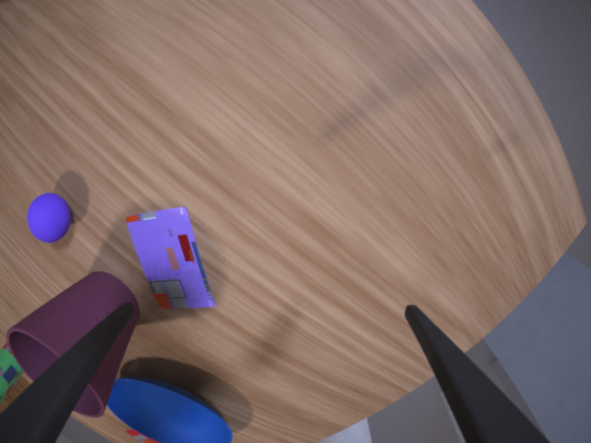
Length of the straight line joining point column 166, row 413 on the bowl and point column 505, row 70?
49.8 centimetres

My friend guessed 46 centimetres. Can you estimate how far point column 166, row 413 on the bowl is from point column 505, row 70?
49.8 centimetres

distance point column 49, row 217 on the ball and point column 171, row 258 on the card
10.4 centimetres

